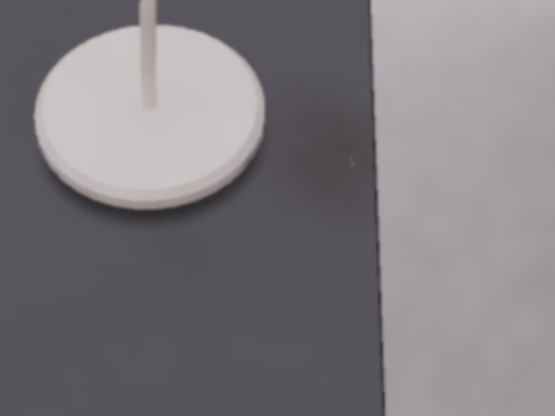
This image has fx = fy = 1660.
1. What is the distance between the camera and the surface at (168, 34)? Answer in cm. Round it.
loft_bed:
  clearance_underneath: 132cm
108
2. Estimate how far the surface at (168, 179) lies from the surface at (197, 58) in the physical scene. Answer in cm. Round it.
10
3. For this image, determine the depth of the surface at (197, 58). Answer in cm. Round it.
107
